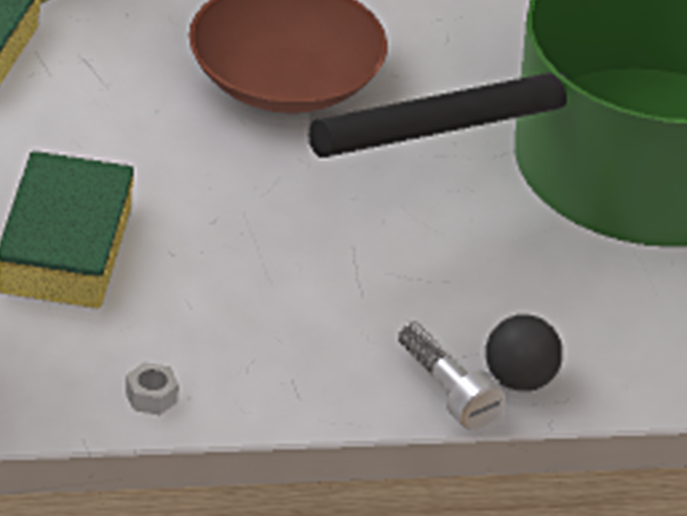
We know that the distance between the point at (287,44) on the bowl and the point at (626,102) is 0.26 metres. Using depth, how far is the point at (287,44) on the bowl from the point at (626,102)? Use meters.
0.26
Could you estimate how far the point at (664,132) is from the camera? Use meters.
2.68
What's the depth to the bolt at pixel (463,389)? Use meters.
2.57
